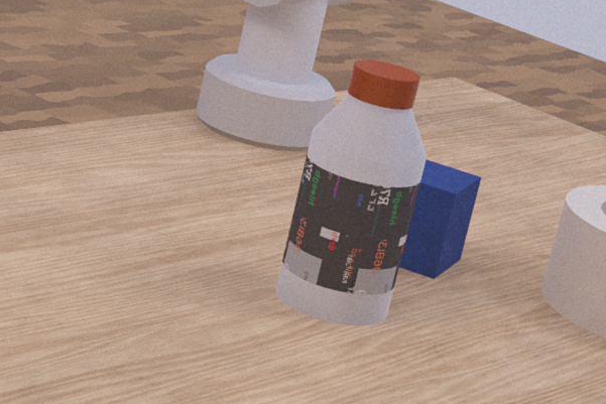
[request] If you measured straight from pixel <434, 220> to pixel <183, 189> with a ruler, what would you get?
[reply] About 135 millimeters apart.
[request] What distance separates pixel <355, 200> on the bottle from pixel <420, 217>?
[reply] Approximately 108 millimeters.
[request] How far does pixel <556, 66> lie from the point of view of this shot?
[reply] Somewhere near 5868 millimeters.
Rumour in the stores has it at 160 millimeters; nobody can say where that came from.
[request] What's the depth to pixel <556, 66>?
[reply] It's about 5868 millimeters away.
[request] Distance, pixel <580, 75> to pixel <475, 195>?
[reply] 4811 millimeters or so.
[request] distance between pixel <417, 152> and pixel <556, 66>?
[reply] Roughly 4959 millimeters.
